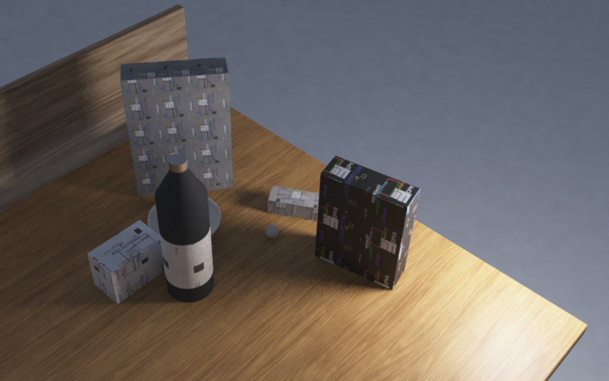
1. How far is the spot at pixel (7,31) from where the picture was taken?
Estimated at 3.29 meters.
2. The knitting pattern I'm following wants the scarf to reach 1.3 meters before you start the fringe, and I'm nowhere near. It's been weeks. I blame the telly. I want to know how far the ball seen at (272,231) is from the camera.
It's 1.5 meters away.
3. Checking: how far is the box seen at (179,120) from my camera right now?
About 1.47 meters.
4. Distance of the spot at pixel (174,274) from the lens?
Looks like 1.34 meters.
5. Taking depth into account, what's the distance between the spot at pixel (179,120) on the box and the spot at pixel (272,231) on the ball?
Estimated: 0.28 meters.
